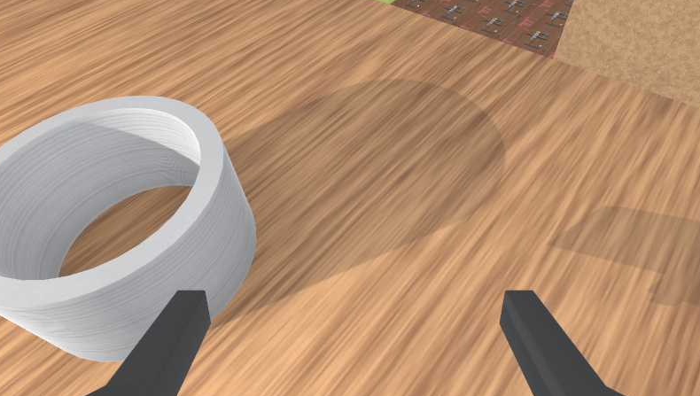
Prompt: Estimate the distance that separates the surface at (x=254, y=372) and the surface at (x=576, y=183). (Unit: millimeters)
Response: 158 mm

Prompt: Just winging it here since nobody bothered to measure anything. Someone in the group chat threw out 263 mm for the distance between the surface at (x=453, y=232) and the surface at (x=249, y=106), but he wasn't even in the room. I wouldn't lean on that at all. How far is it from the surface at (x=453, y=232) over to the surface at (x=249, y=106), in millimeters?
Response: 137 mm

